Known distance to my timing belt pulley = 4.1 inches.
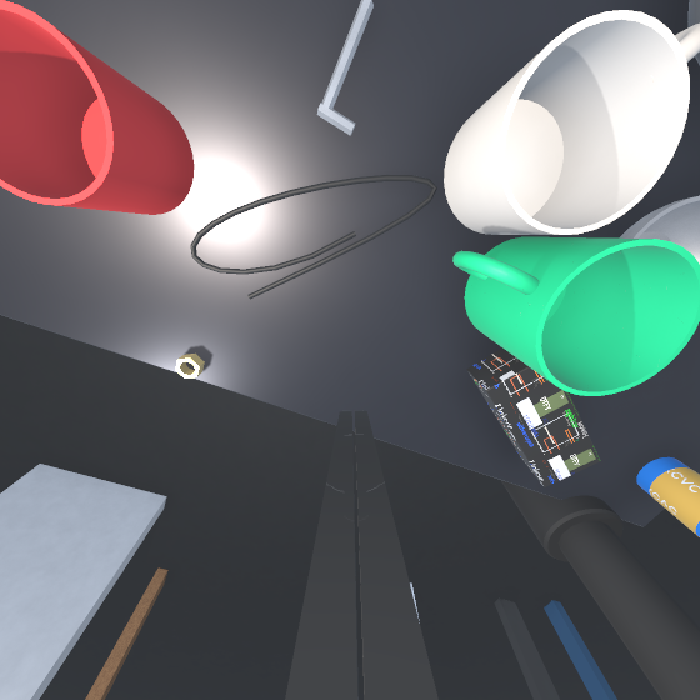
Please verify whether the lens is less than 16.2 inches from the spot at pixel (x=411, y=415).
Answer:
Yes.
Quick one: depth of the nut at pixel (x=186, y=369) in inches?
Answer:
10.3 inches.
